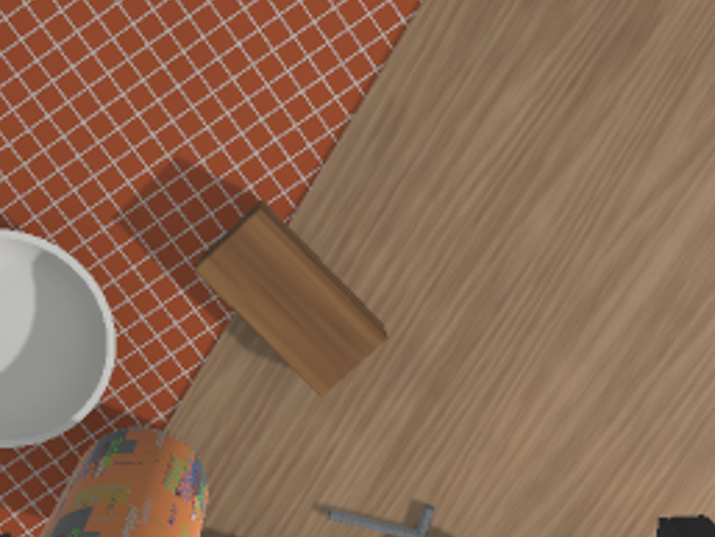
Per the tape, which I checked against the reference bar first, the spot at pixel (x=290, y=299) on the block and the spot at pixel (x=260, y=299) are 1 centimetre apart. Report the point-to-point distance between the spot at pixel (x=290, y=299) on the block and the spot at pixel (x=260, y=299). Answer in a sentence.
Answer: I get 1 centimetre.
